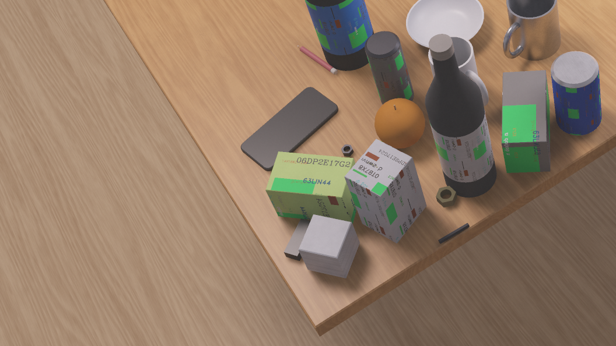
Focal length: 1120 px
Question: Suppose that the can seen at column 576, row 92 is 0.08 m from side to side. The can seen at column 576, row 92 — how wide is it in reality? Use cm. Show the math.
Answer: Real size = 8.0 cm (as stated)
Answer: 8.0 cm
